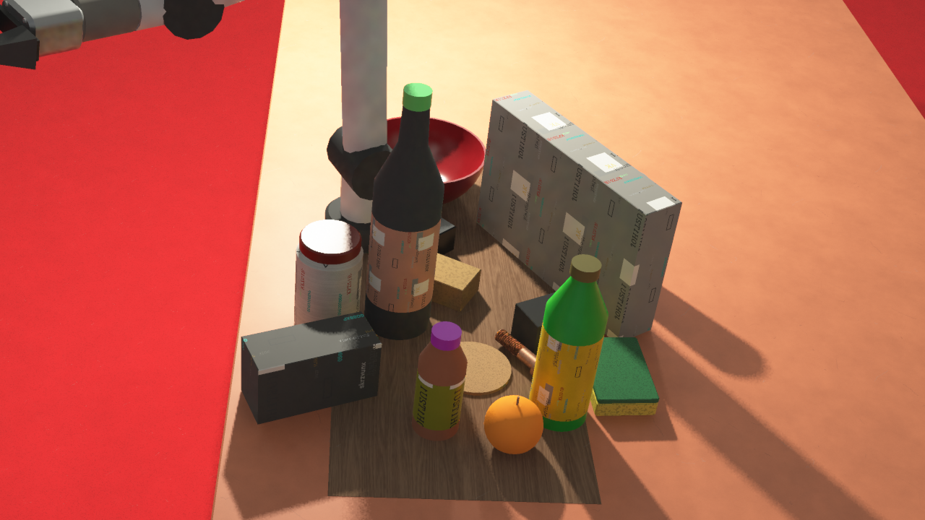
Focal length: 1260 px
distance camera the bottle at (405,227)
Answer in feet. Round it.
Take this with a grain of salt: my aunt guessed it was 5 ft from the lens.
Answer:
4 ft
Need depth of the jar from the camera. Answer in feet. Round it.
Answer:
4 ft
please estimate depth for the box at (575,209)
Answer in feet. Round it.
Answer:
5 ft
